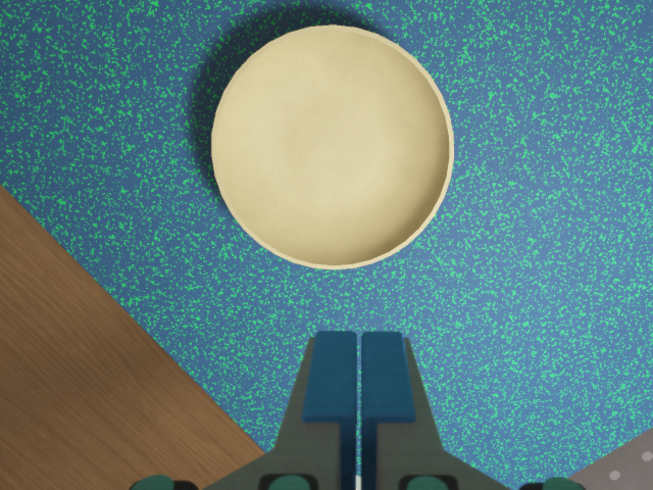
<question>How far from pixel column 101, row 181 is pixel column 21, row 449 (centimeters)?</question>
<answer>126.1 centimeters</answer>
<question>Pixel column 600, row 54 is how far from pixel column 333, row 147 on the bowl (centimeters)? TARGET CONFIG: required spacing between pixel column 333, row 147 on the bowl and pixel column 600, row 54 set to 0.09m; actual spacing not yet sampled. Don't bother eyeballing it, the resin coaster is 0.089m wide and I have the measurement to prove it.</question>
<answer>19.9 centimeters</answer>
